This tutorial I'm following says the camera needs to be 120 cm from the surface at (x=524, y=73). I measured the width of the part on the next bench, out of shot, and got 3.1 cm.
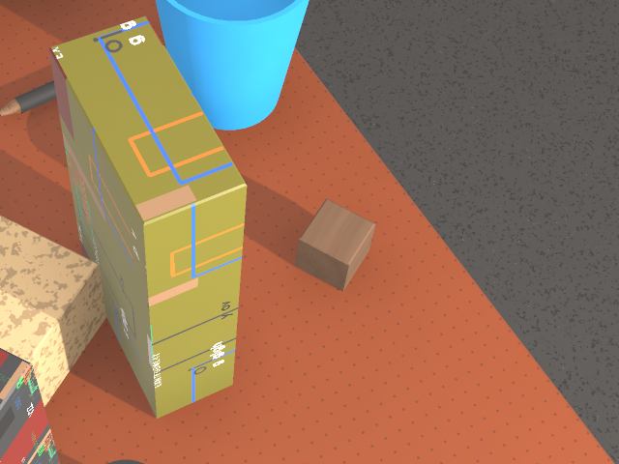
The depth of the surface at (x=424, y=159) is 150 cm.
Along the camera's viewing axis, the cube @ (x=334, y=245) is 60 cm out.
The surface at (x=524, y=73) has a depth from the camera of 159 cm.
